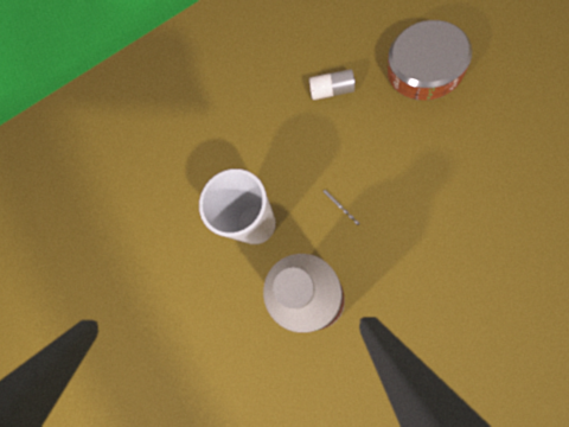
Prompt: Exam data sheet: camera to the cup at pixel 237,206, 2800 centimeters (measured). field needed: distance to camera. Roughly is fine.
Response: Roughly 45 centimeters. The 2800 centimeters figure must have the wrong number or unit.

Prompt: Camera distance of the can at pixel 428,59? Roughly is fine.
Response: Roughly 45 centimeters.

